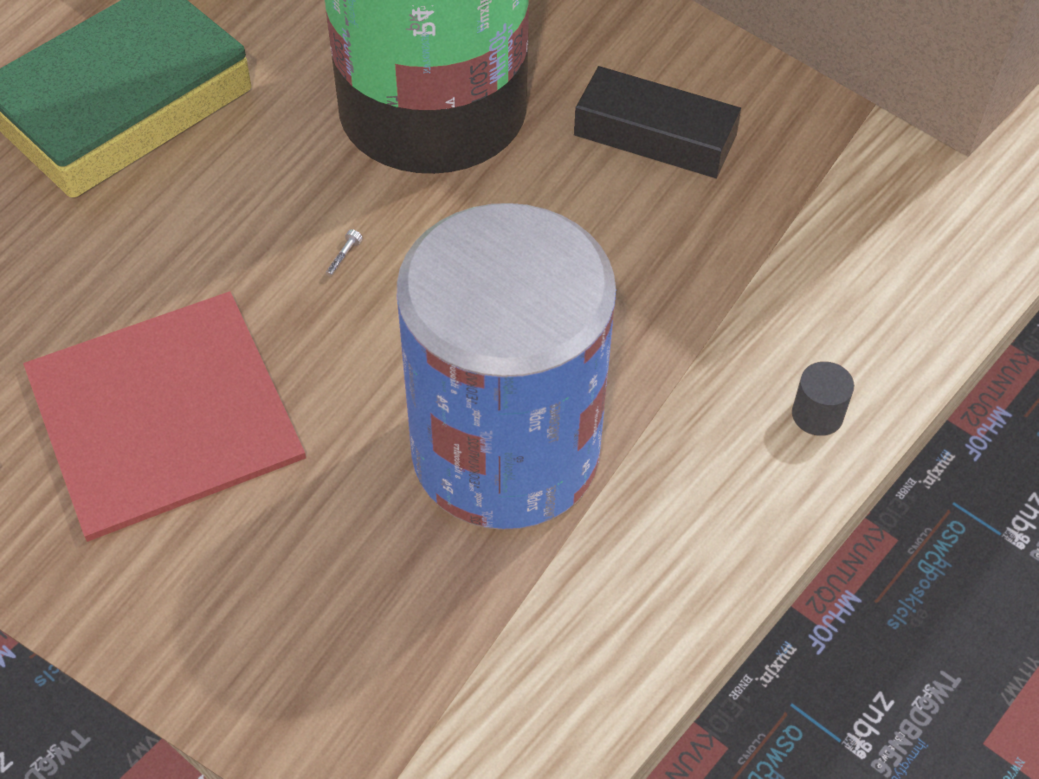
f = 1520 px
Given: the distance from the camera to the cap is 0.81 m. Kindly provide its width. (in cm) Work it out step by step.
Distance from the camera ≈ 81.0 cm (as stated)
Opposite edges: (797, 390), (848, 407)
Span in the image = sqrt((848 - 797)^2 + (407 - 390)^2) = 54 px
Physical span = distance from the camera * span in the image / focal length = 81.0 * 54 / 1520 = 2.9 cm
